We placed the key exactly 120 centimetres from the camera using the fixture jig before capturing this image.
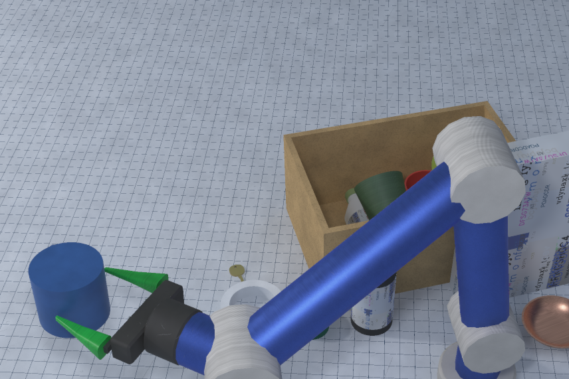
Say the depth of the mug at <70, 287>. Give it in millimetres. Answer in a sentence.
The distance between the lens and the mug at <70, 287> is 839 mm.
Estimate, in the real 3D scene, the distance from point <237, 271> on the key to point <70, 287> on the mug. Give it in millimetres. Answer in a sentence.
As the crow flies, point <237, 271> on the key to point <70, 287> on the mug is 382 mm.
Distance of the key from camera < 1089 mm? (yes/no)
No
